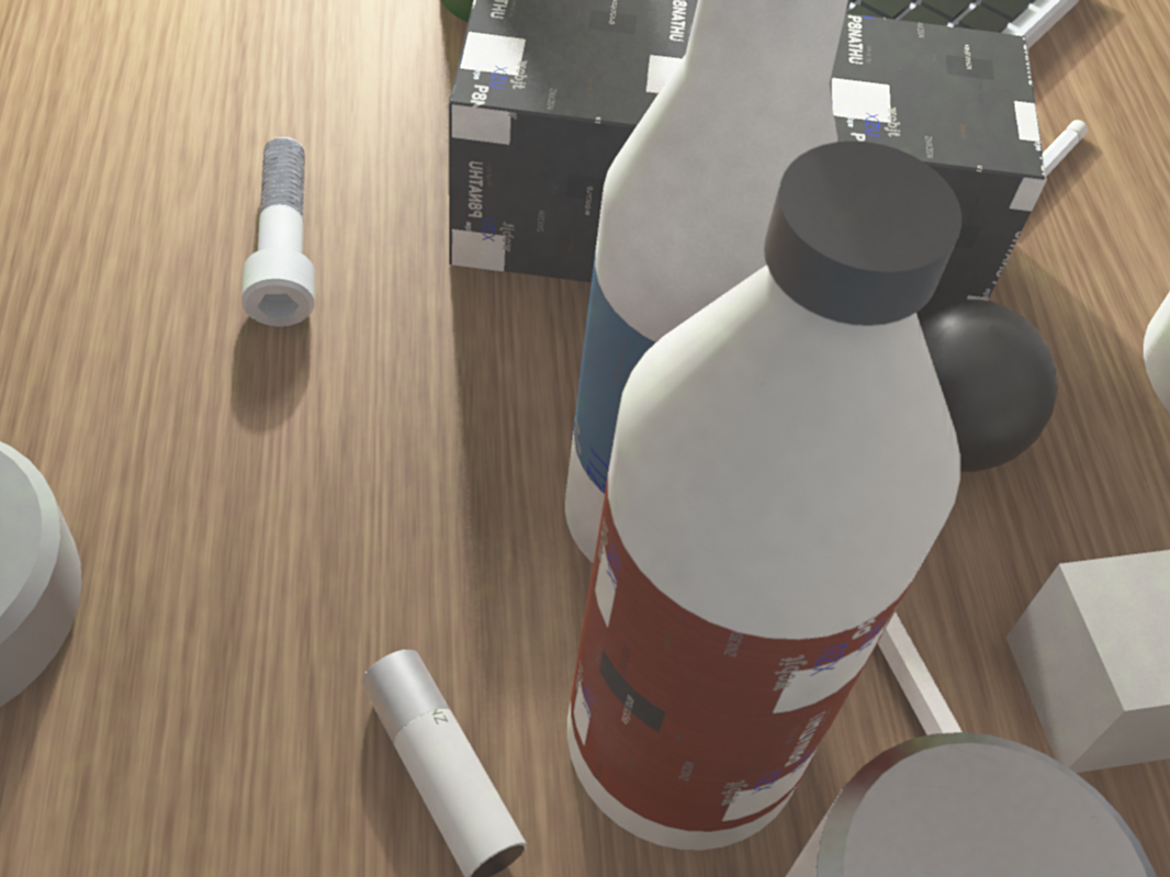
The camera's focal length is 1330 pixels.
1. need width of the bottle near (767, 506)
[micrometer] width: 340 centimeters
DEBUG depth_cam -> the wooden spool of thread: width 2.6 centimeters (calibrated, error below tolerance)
About 6.7 centimeters, going by the photo. Is 340 centimeters a typo?
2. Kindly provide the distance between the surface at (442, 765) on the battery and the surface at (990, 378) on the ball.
around 20.2 centimeters
